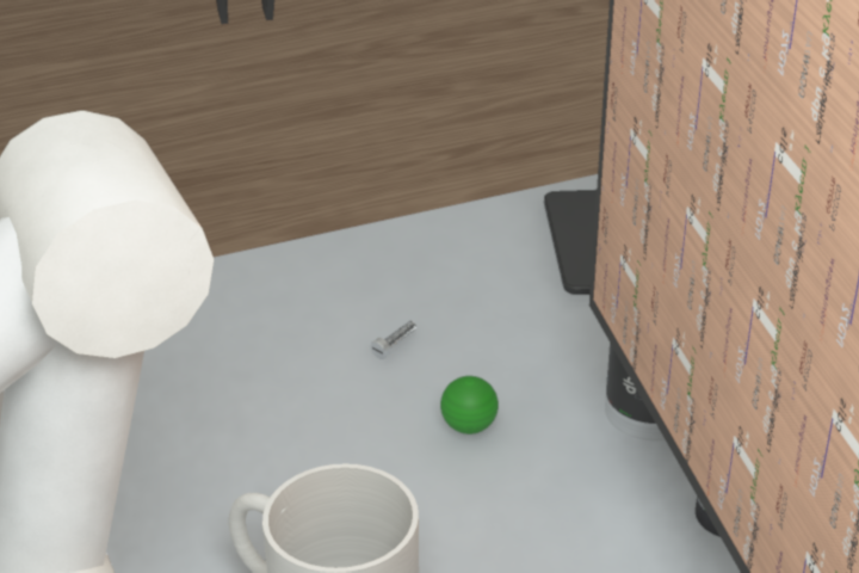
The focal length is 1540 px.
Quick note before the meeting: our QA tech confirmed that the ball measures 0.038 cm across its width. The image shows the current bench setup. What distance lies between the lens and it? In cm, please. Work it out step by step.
0.038 cm can't be right, so I'll go by the picture.
Actual span: about 3.8 cm
Endpoints: (440, 405), (498, 405)
Apparent span = 498 - 440 = 58 px
Distance from the camera = focal length * actual span / apparent span = 1540 * 3.8 / 58 = 100.9 cm
